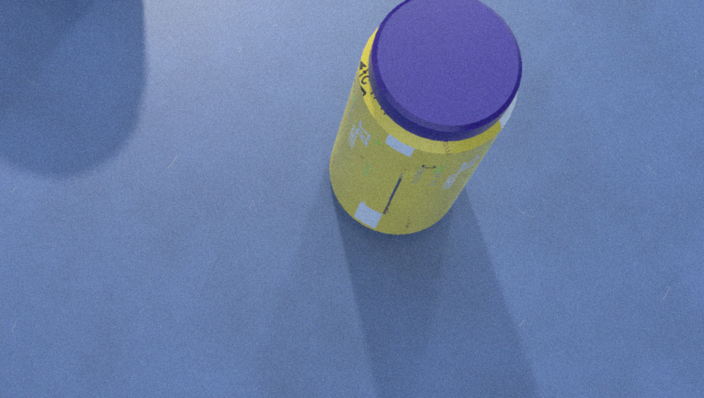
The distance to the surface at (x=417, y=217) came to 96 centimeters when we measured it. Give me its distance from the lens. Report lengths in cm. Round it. It's 96 centimeters away.
